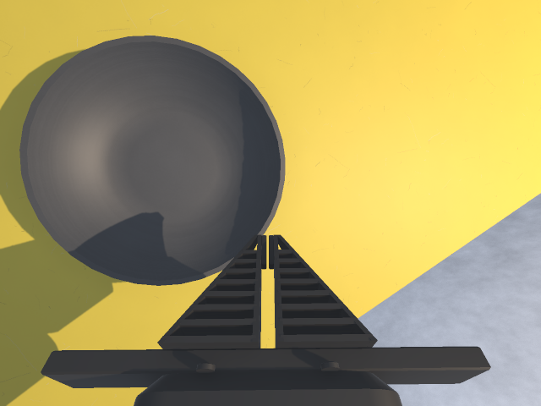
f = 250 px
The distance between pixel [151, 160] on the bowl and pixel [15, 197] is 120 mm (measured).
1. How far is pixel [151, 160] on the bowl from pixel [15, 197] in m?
0.12 meters
